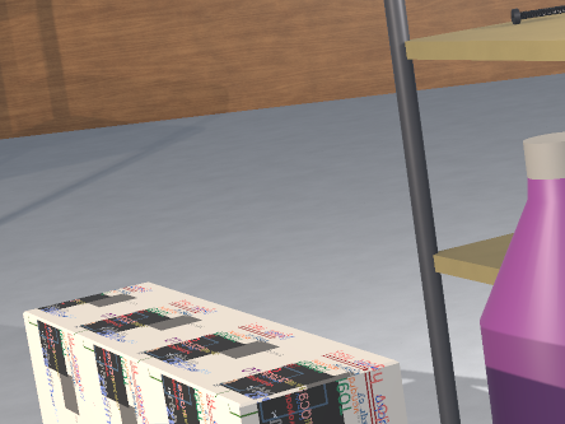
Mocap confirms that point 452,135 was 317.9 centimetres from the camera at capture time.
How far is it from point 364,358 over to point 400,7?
73.3 centimetres.
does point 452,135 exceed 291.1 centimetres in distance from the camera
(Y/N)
Y.
